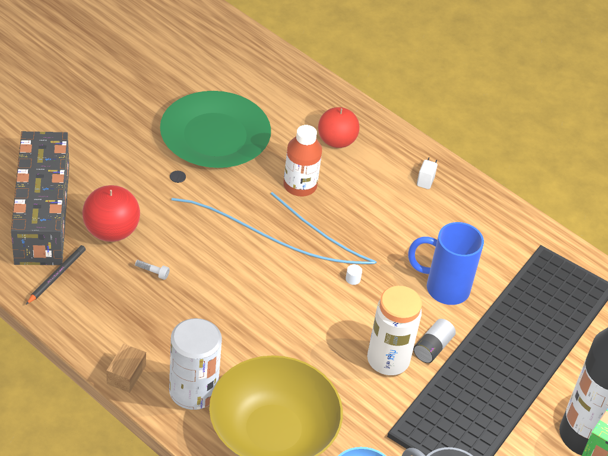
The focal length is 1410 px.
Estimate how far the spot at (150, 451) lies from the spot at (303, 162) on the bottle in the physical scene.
0.72 metres.
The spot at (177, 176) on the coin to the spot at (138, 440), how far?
0.62 metres.
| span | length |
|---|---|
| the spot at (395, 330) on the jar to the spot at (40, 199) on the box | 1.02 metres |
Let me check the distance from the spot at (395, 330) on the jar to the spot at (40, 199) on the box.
1.02 metres.
